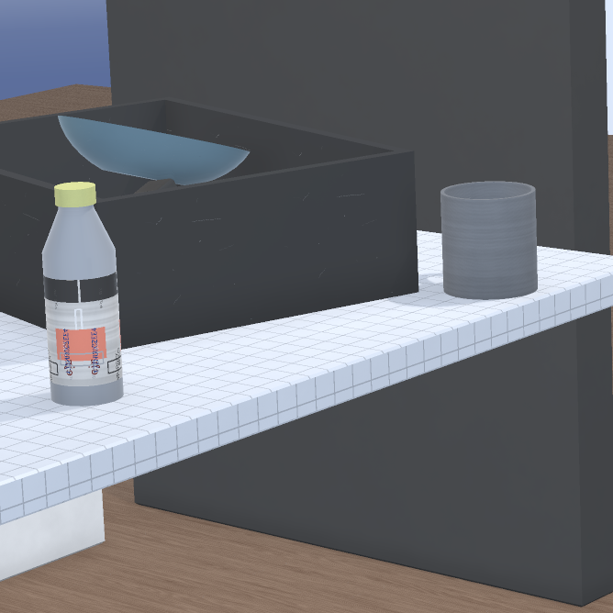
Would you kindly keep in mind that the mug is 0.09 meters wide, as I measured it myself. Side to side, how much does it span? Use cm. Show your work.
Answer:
Actual size = 9.0 cm (as stated)
Answer: 9.0 cm
